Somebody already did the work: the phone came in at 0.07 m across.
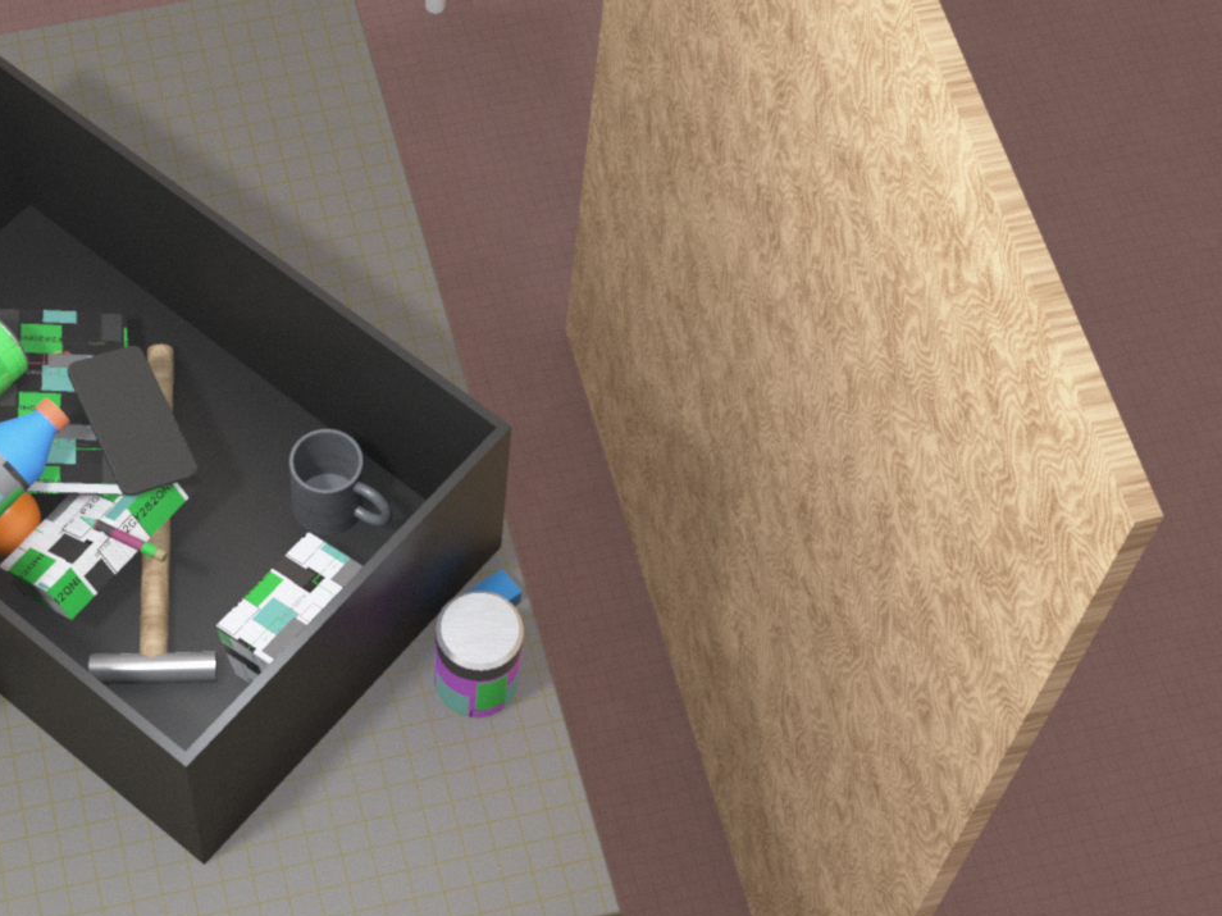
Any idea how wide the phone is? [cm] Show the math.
Real size ≈ 7.0 cm (given)
Answer: 7.0 cm
